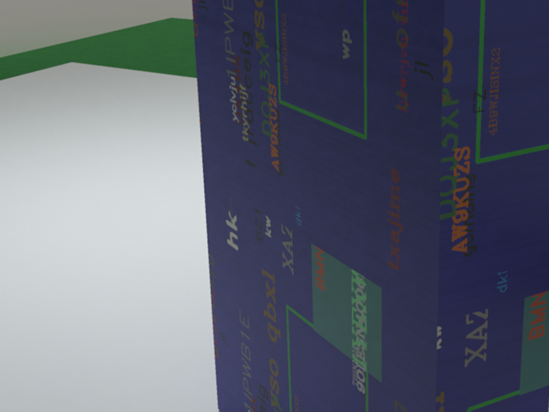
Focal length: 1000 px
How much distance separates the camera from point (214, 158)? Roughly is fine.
About 48 centimeters
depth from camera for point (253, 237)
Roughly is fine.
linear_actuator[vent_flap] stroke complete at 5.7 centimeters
About 45 centimeters
